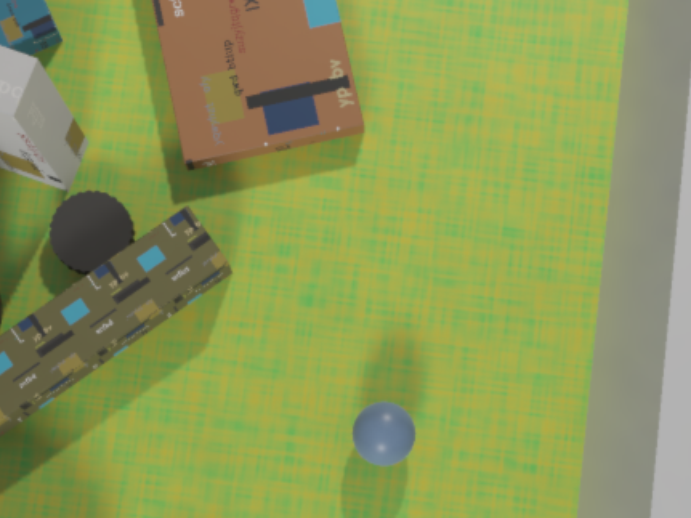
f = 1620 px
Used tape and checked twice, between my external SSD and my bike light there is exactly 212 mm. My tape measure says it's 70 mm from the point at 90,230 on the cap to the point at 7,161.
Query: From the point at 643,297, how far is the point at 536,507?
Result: approximately 222 mm
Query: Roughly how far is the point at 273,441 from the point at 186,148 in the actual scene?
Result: approximately 199 mm
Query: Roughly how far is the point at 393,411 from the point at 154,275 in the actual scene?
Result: approximately 173 mm
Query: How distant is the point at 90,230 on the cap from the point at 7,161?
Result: 70 mm
